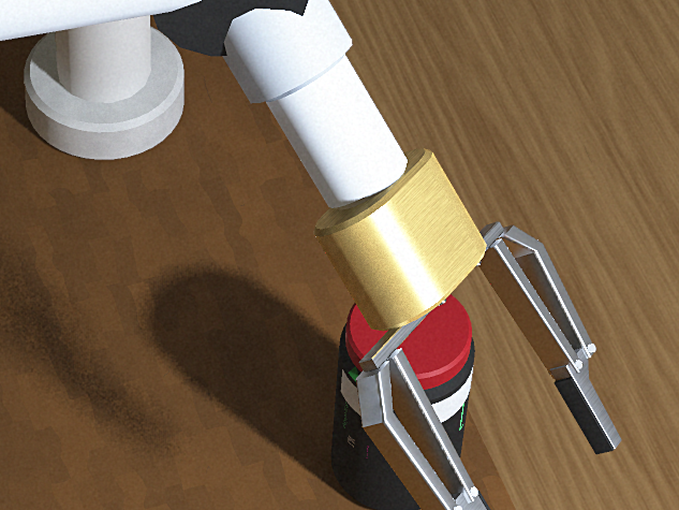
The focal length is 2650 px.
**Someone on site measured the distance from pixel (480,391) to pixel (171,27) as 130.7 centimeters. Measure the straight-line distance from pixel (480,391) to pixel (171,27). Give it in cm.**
130.7 centimeters

